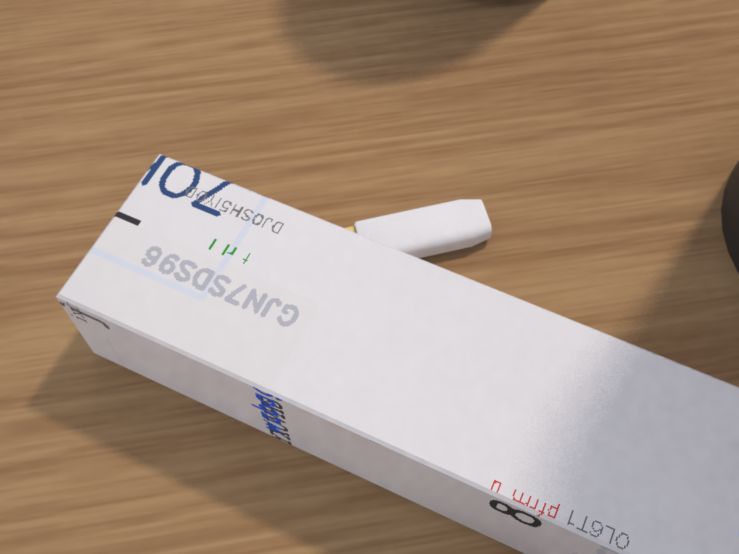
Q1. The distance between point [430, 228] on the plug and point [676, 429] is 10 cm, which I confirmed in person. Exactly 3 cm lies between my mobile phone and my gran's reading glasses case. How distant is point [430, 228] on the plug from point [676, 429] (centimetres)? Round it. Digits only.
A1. 10

